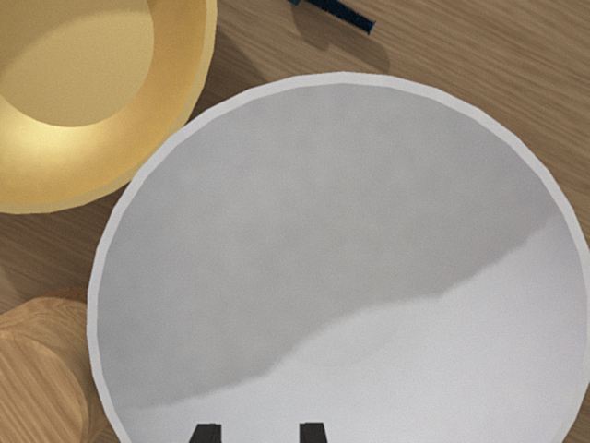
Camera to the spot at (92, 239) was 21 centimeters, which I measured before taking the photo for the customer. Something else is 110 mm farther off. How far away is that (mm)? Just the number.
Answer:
320
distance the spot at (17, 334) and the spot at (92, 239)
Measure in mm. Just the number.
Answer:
62
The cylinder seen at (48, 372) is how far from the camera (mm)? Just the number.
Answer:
156
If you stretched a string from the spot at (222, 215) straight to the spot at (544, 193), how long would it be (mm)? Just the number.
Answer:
123
